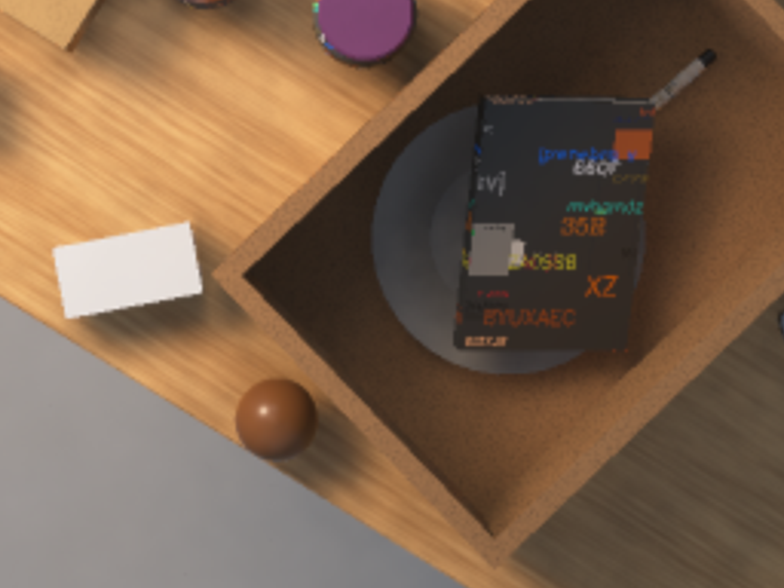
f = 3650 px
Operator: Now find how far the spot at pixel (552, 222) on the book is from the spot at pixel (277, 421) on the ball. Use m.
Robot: 0.23 m
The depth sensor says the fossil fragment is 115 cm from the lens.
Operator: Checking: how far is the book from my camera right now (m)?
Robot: 2.42 m
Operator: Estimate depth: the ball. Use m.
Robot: 2.43 m
